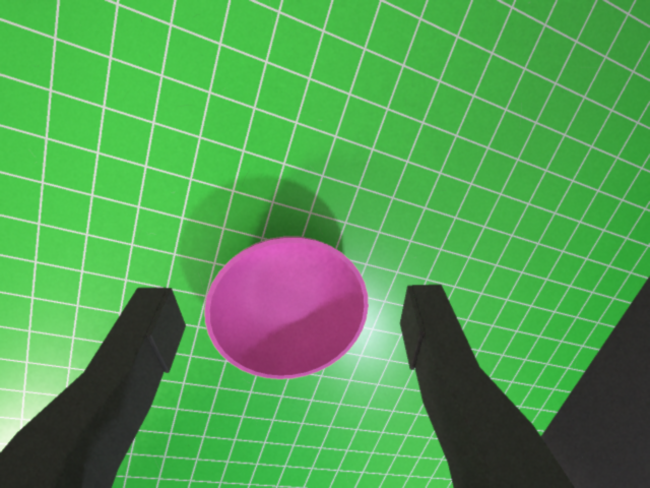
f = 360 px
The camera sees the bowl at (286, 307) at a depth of 25.3 centimetres.
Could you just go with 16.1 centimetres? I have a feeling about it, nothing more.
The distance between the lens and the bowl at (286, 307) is 25.3 centimetres.
